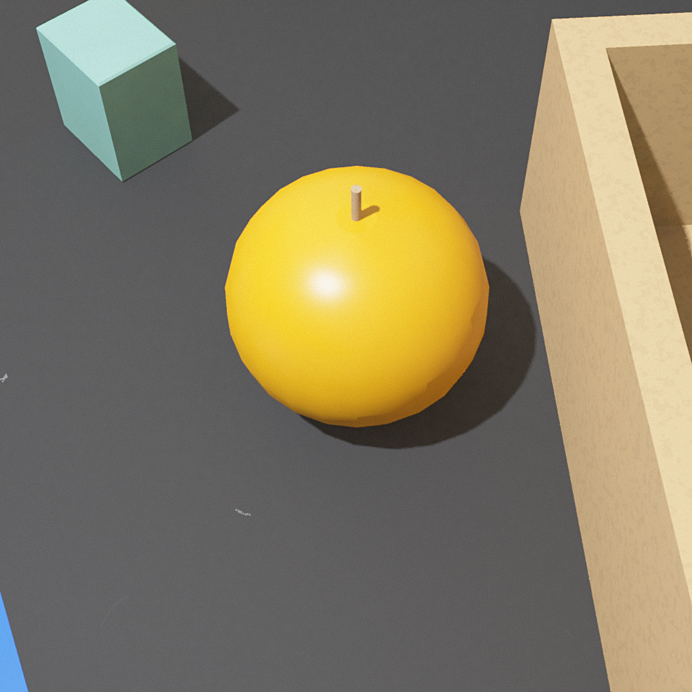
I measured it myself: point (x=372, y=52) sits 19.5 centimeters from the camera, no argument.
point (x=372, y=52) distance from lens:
19.5 centimeters.
